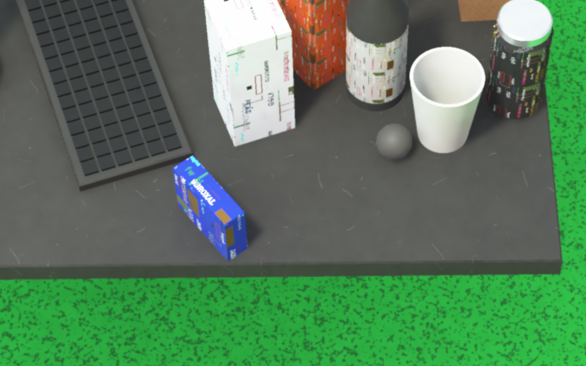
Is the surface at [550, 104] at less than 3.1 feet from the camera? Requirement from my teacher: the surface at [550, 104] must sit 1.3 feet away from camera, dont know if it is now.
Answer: No
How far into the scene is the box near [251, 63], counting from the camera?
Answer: Approximately 5.9 feet
